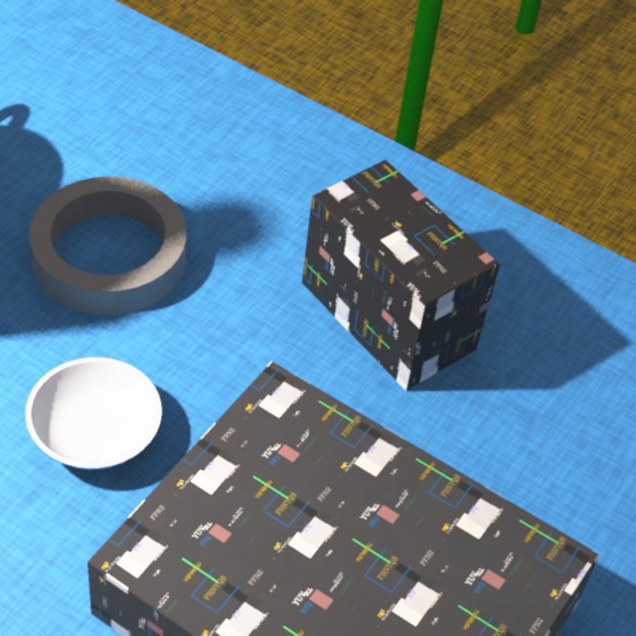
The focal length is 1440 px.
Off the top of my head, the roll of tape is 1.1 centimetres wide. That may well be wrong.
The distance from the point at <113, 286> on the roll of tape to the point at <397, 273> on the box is 18.5 centimetres.
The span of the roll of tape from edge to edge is 10.2 centimetres.
